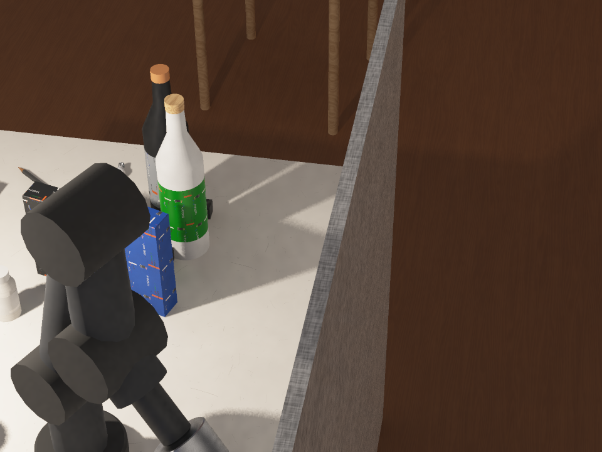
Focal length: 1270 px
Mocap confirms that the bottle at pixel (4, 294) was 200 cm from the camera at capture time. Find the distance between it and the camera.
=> That's 200 cm.
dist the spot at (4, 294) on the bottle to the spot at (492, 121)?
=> I get 194 cm.
